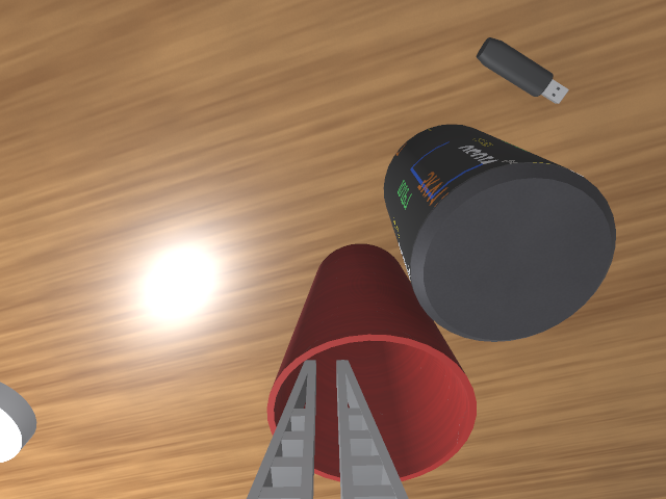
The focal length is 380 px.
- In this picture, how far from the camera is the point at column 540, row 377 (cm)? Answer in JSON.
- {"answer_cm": 30.2}
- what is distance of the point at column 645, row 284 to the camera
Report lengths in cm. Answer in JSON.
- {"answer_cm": 26.4}
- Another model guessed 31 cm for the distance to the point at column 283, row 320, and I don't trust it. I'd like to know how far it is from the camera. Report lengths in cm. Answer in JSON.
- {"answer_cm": 28.4}
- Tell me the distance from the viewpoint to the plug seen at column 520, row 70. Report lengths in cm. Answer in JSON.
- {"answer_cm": 19.9}
